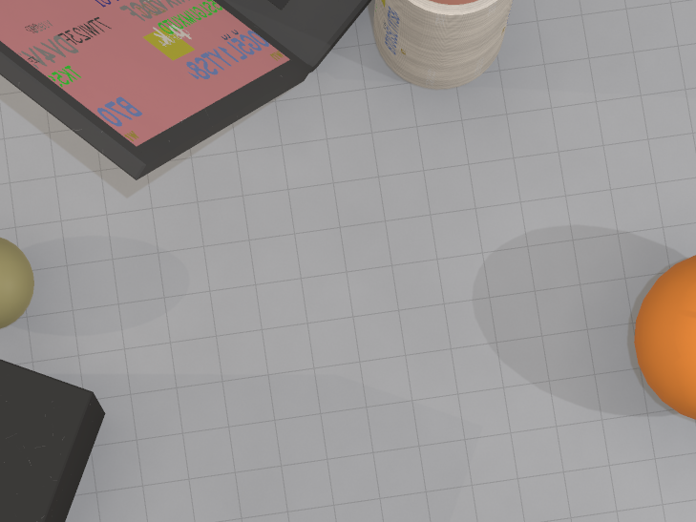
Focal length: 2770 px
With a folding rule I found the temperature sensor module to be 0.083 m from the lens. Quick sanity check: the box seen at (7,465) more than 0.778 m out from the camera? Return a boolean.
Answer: true
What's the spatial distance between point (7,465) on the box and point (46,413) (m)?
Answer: They're about 0.027 m apart.
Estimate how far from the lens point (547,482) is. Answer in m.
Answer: 1.242 m, roughly.
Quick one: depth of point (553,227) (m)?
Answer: Roughly 1.263 m from the viewpoint.
